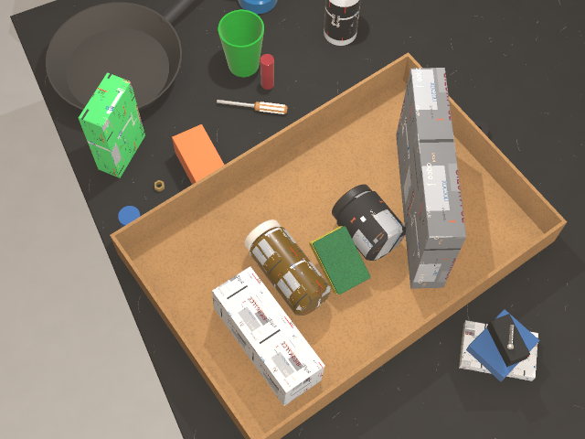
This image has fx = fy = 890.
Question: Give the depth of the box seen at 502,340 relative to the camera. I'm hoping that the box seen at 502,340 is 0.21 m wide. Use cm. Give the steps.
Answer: Actual size ≈ 3.9 cm
Opposite edges: (496, 346), (520, 334)
Apparent size = √((520 - 496)² + (346 - 334)²) = 27 px
Depth = focal length · actual size / apparent size = 890 · 3.9 / 27 = 128.6 cm
